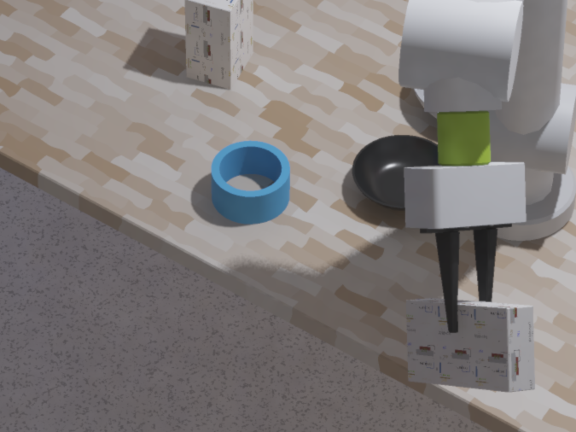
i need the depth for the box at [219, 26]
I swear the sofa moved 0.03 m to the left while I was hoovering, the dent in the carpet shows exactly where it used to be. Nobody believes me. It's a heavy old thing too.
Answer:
3.79 m or so.
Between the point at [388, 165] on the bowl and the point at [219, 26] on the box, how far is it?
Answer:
Estimated: 0.27 m.
